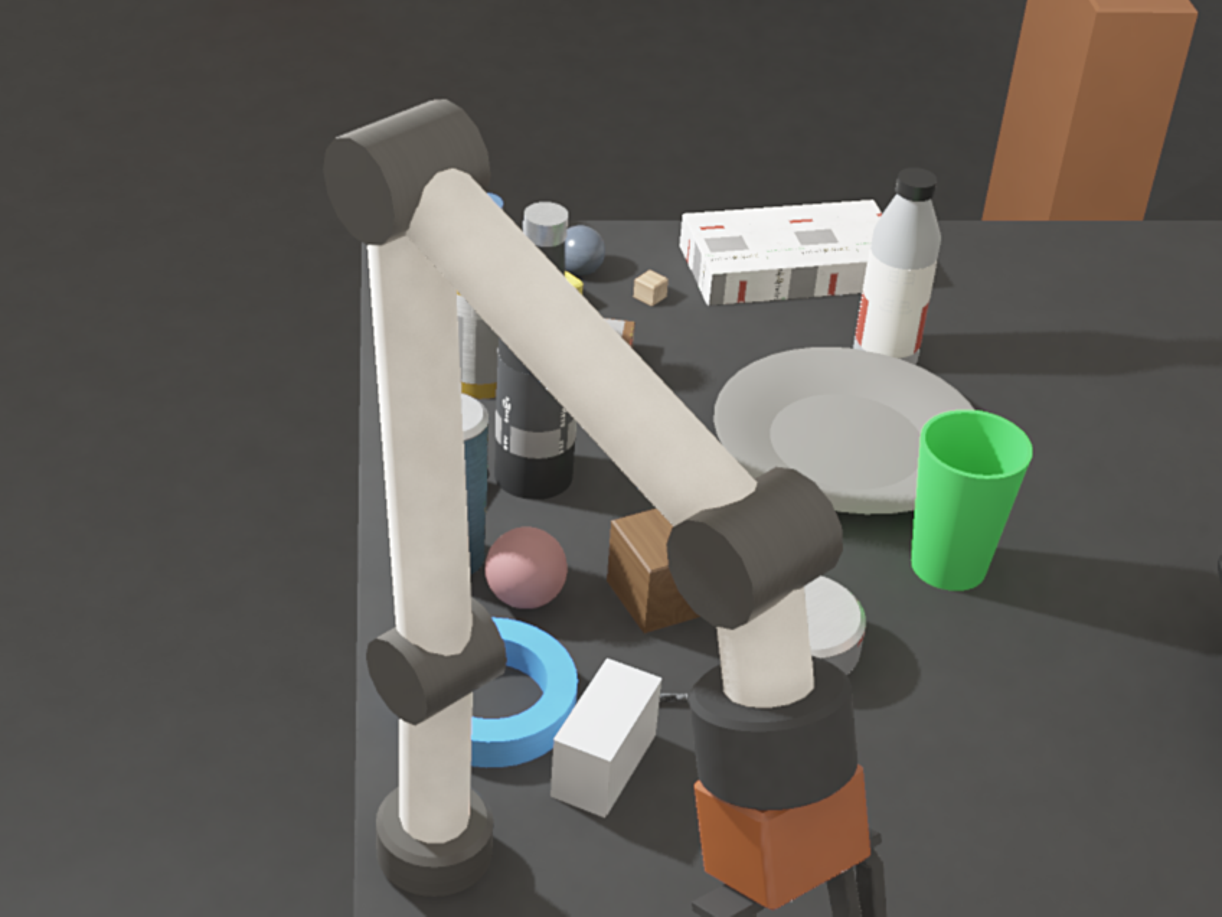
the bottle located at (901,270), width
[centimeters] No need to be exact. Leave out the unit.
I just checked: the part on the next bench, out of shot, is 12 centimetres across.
5
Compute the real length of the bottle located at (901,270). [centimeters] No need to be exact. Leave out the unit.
16
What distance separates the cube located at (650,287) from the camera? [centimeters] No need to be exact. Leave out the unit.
169
